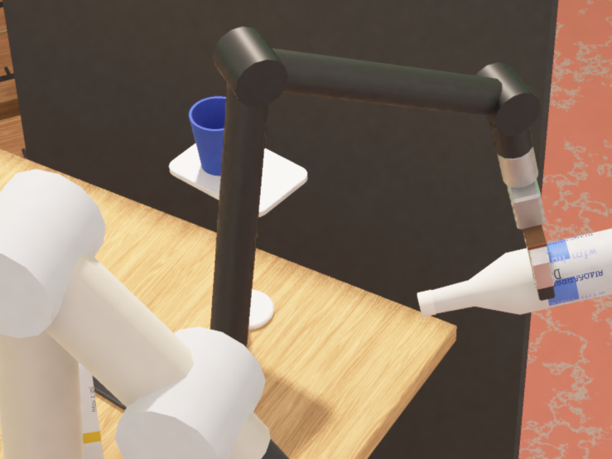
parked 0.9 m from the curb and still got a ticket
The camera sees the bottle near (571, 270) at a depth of 2.2 m.
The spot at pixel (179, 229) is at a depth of 2.6 m.
